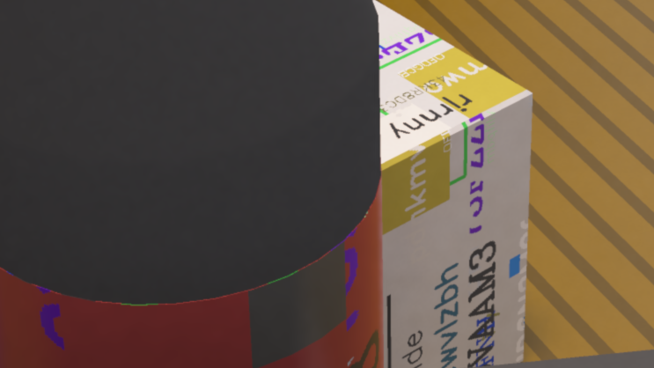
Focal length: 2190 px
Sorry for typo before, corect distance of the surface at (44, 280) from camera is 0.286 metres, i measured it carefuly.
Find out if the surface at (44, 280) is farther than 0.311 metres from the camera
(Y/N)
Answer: N.
